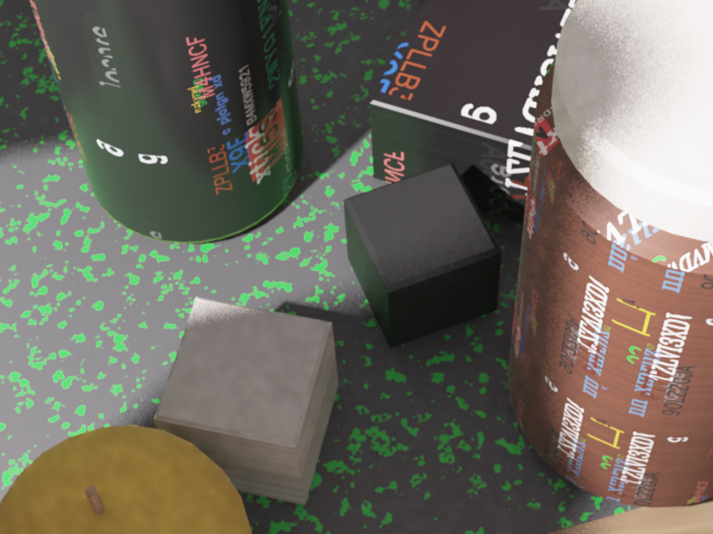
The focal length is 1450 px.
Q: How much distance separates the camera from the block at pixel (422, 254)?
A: 38 cm
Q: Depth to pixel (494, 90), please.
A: 41 cm
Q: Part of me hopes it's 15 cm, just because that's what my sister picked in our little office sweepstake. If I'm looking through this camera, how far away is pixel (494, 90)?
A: 41 cm
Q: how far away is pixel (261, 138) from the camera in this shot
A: 40 cm
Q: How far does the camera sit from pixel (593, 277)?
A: 30 cm
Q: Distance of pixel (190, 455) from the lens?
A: 34 cm
